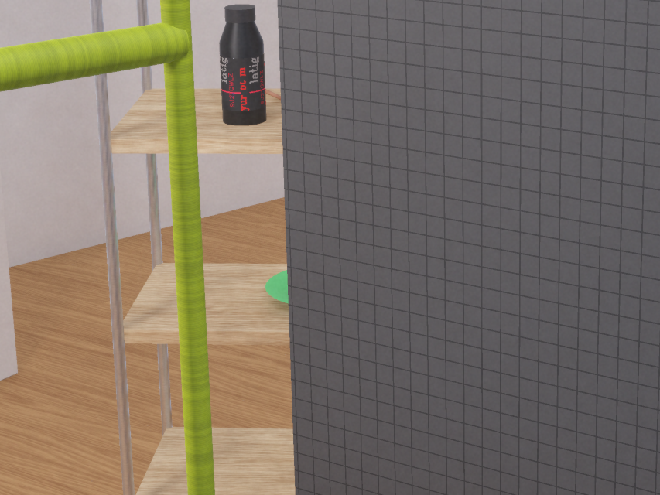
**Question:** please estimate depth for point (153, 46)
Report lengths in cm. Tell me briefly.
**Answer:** The camera depth at point (153, 46) is 60.1 cm.

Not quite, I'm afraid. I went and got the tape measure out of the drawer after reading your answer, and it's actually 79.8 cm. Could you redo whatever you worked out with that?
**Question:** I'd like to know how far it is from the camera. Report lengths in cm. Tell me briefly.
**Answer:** Point (153, 46) sits 79.8 cm from the camera.

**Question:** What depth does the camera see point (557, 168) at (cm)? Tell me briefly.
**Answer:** Along the camera's viewing axis, point (557, 168) is 112.7 cm out.

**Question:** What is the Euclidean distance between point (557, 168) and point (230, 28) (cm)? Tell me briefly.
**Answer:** As the crow flies, point (557, 168) to point (230, 28) is 133.2 cm.

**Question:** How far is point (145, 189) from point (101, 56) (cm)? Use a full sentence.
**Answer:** A straight line from point (145, 189) to point (101, 56) would be 472 cm long.

